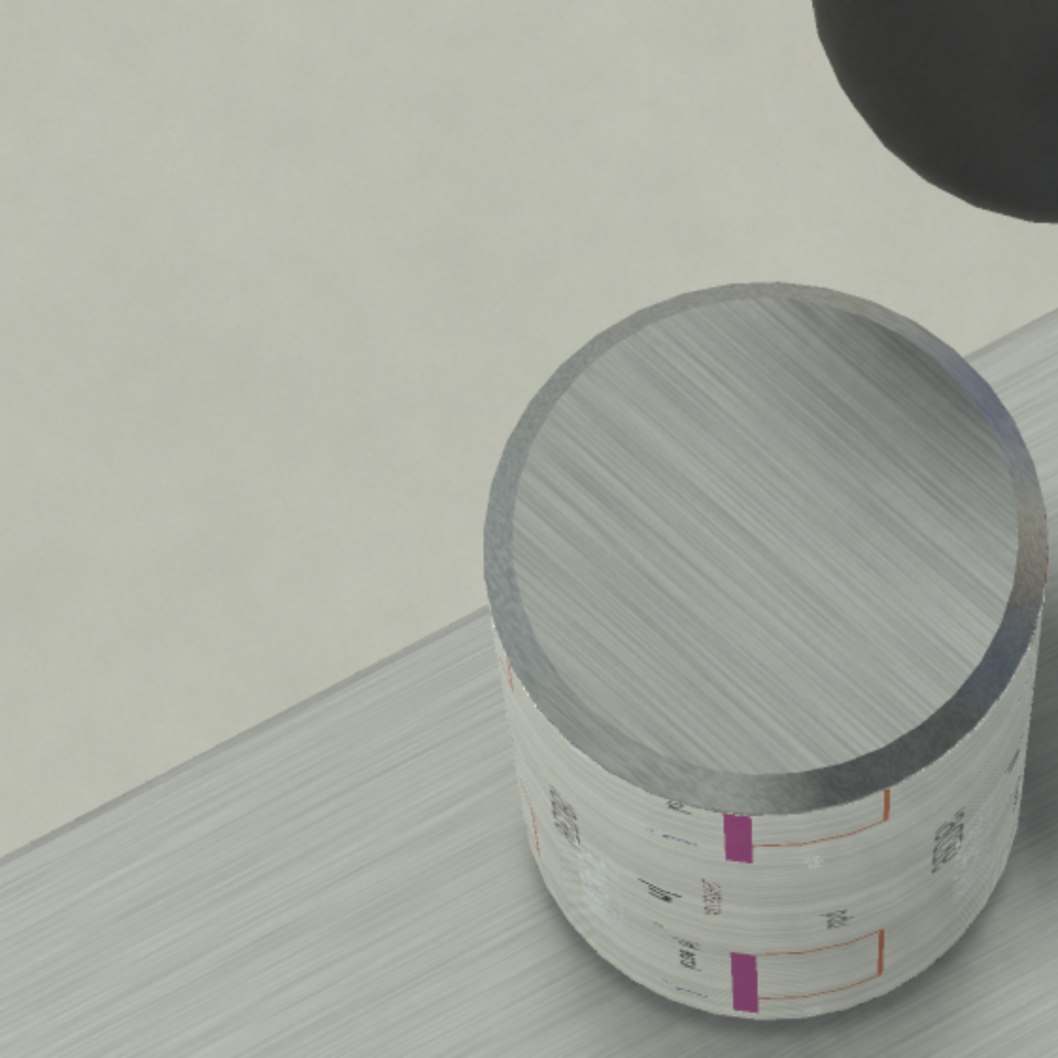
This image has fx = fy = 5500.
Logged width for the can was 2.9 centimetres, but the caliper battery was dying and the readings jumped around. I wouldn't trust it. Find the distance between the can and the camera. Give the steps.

True span ≈ 7.0 cm
Edge pixels: (497, 650), (1036, 650)
Span in pixels = 1036 − 497 = 539 px
Distance = focal length × true span ÷ span in pixels = 5500 × 7.0 ÷ 539 = 71.4 cm
